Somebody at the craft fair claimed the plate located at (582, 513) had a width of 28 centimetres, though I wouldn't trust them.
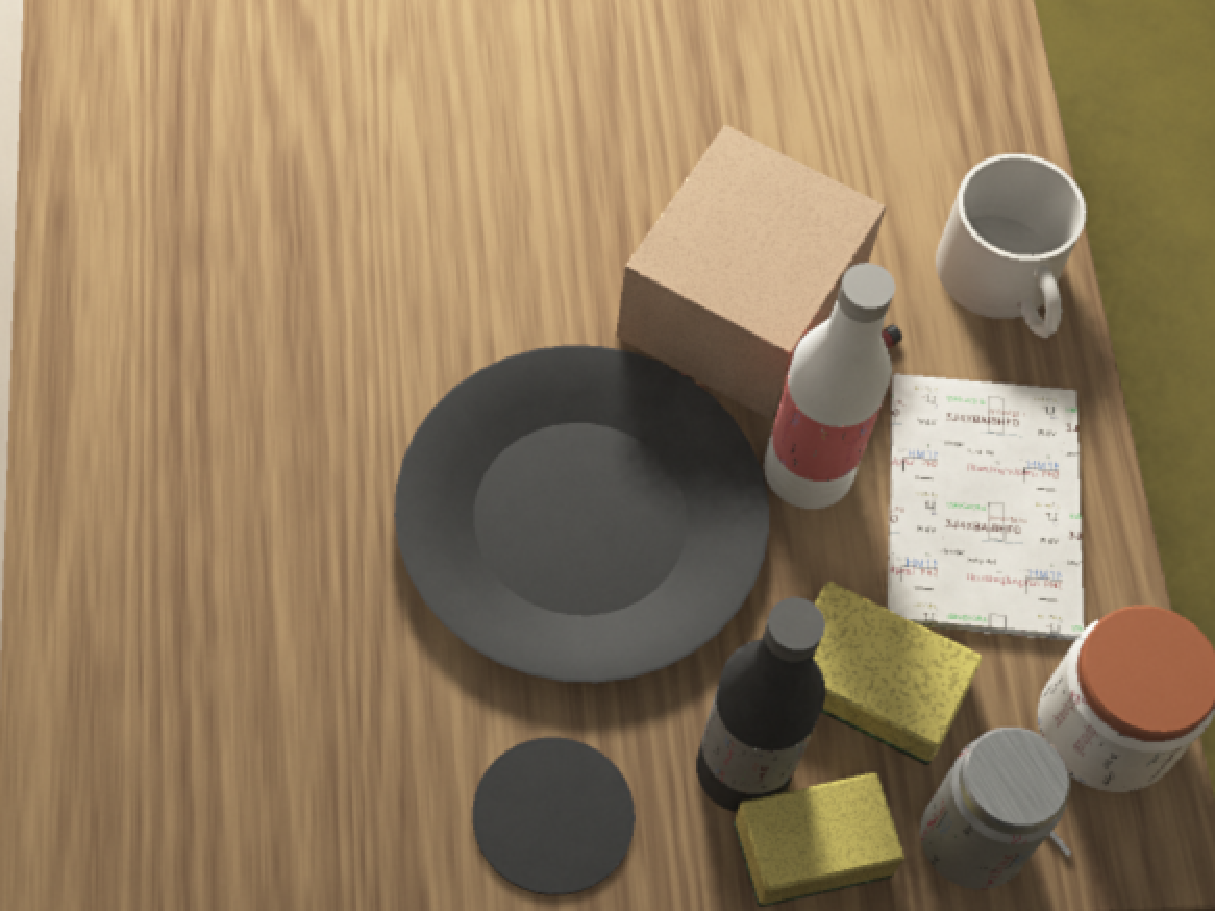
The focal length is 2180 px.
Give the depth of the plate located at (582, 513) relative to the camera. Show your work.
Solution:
Real size ≈ 24.3 cm
Edges: (394, 512), (767, 512)
Apparent size = 767 - 394 = 373 px
Depth = focal length × real size / apparent size = 2180 × 24.3 / 373 = 142.0 cm
